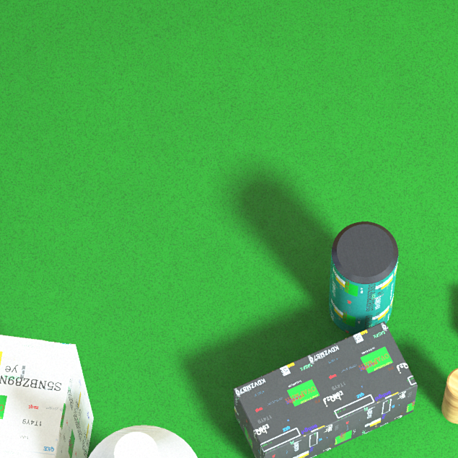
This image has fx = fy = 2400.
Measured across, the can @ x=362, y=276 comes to 5 cm.
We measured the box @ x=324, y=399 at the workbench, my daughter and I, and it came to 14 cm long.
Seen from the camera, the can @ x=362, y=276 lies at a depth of 187 cm.
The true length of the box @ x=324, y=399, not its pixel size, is 14 cm.
